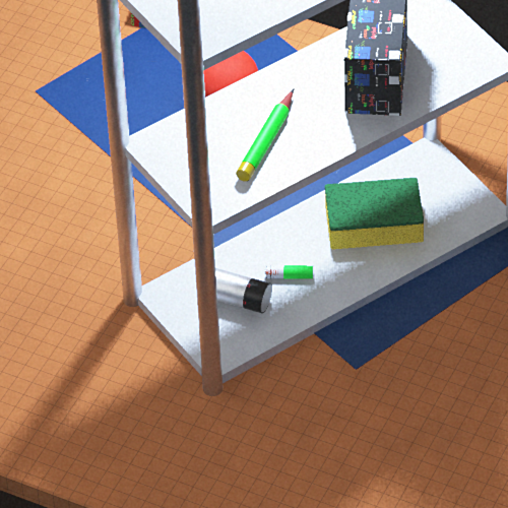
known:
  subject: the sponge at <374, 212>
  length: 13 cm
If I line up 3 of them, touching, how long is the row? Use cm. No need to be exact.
That would be 39 cm.
